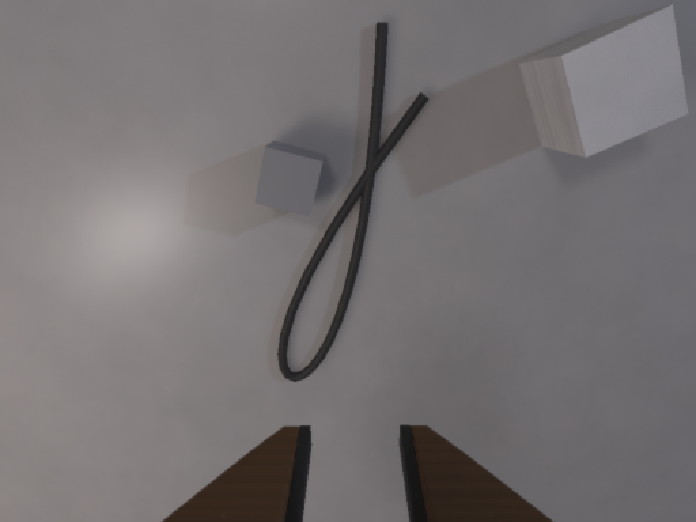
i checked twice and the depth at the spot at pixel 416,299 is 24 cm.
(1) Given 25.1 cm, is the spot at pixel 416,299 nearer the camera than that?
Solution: yes
